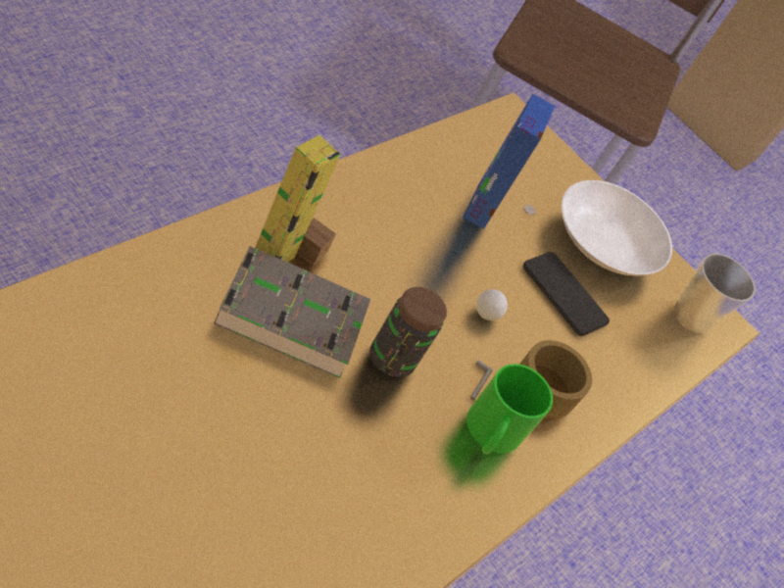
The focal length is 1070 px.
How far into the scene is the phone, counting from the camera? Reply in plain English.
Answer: 1.56 m, roughly.
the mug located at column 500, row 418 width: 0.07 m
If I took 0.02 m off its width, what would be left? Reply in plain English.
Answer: Going by the figure you gave, it's 0.05 m.
